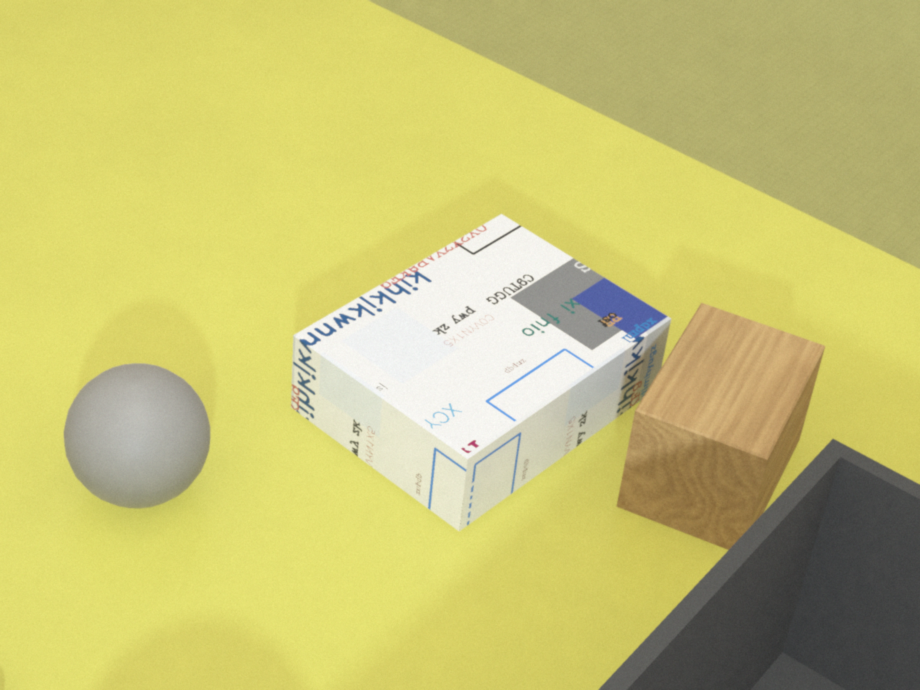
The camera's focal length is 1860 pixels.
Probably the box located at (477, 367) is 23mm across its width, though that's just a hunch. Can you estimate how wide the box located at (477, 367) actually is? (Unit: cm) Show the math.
Depth ≈ 55.3 cm
Opposite edges: (351, 451), (597, 273)
Size in the image = √((597 - 351)² + (451 - 273)²) = 304 px
Physical size = depth · size in the image / focal length = 55.3 · 304 / 1860 = 9.0 cm
